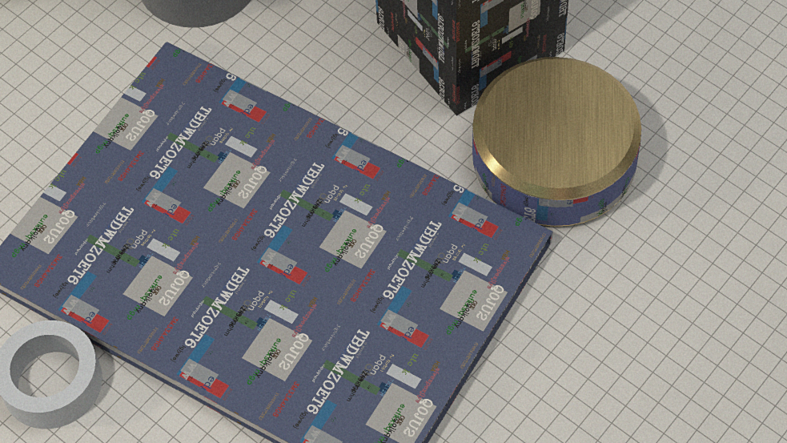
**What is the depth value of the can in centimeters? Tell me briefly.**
89 cm or so.

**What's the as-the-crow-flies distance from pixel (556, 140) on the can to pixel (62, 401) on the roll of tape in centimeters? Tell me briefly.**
Just about 26.6 cm.

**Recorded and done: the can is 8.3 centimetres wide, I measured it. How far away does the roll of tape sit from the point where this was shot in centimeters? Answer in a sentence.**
It's 82 cm away.

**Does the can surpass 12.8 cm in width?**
no

